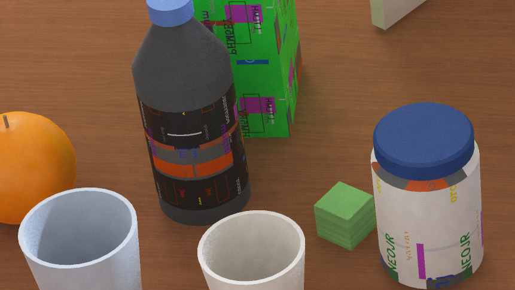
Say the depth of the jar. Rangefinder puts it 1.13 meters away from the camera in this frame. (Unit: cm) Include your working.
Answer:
Distance from the camera: about 113.0 cm (given)
There's nothing to calculate: the depth is 113.0 cm.
